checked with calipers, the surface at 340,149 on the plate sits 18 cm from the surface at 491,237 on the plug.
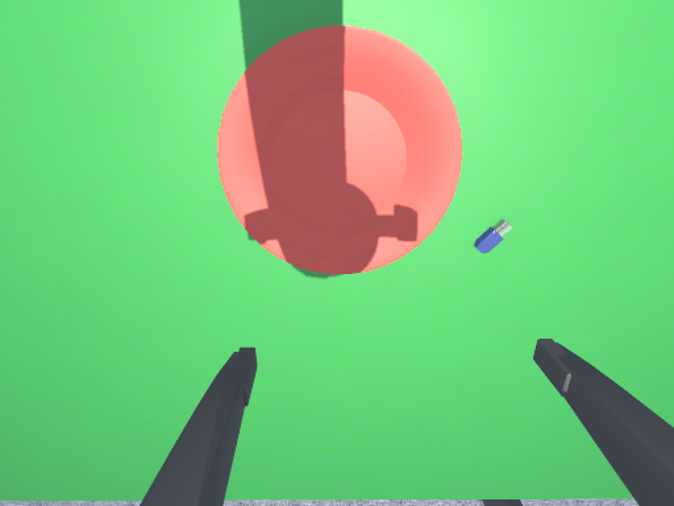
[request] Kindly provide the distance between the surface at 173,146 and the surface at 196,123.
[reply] ~3.4 cm
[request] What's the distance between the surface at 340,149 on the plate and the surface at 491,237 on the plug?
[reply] 18 cm
